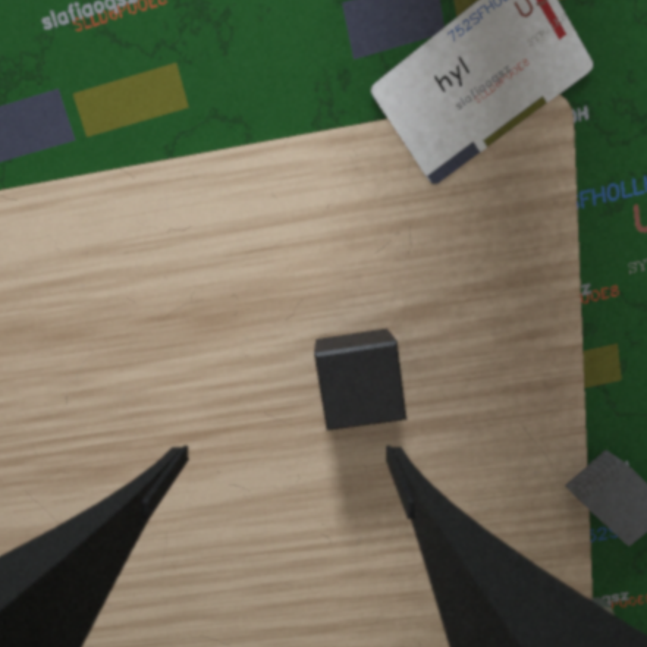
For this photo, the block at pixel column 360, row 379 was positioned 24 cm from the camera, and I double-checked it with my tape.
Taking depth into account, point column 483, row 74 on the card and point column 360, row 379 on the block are 18.8 cm apart.
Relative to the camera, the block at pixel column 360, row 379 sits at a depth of 24 cm.
